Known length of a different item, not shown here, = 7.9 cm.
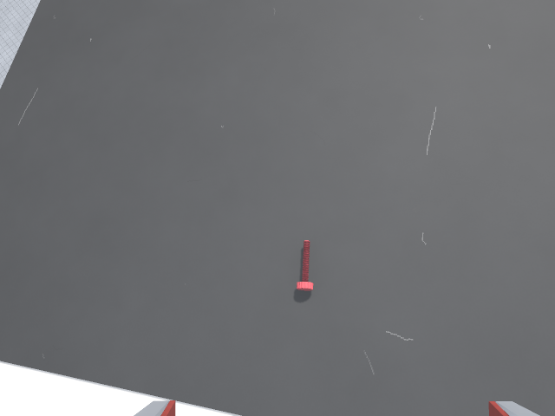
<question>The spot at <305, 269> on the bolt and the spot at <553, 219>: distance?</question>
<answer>~14.2 cm.</answer>
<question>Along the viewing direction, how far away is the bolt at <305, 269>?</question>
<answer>~24.1 cm.</answer>
